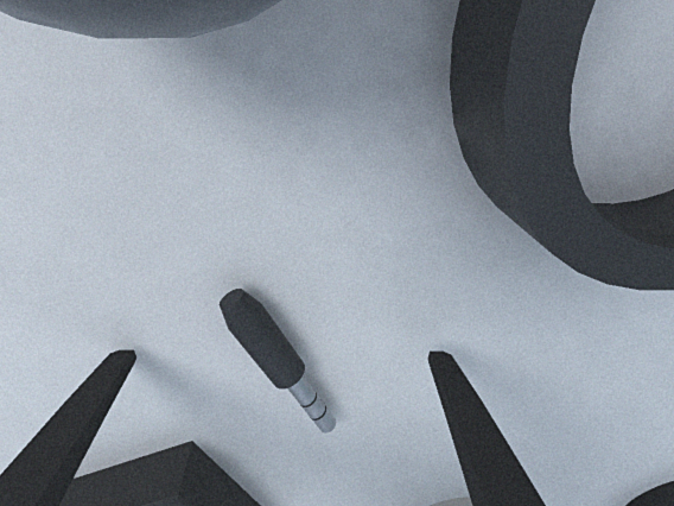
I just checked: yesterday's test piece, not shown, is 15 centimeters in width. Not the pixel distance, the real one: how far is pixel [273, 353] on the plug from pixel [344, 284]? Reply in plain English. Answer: Looks like 2.7 centimeters.
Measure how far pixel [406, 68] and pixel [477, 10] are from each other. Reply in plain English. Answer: It's about 1.6 centimeters.
